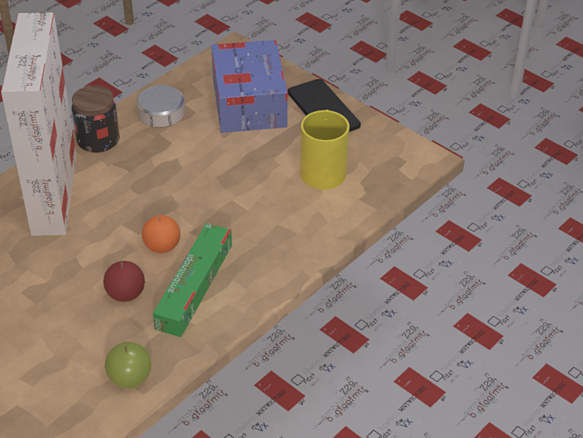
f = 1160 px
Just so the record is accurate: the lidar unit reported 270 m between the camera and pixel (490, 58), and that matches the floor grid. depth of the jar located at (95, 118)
Approx. 1.94 m

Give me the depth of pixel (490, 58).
I think there's been a mix-up: it looks like 3.54 m, not 270 m.

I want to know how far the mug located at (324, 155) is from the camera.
Approx. 1.88 m

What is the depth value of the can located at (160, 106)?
Approx. 2.04 m

